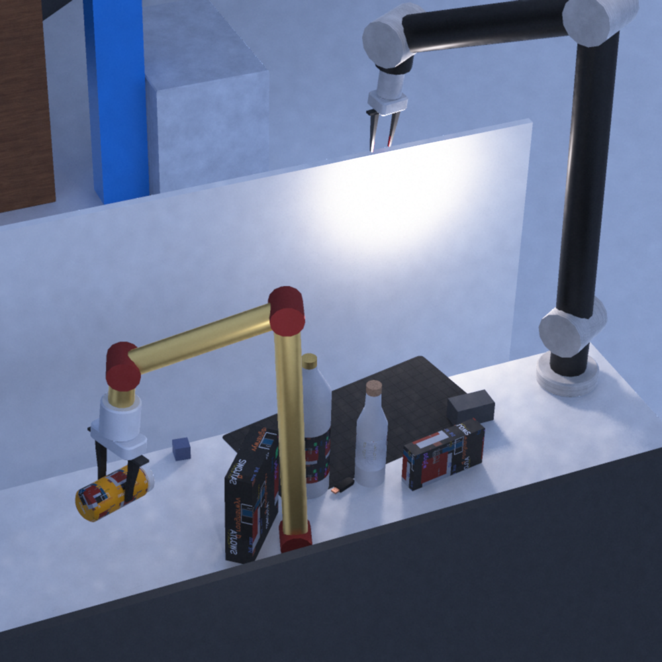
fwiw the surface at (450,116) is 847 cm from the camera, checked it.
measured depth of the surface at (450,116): 847 cm
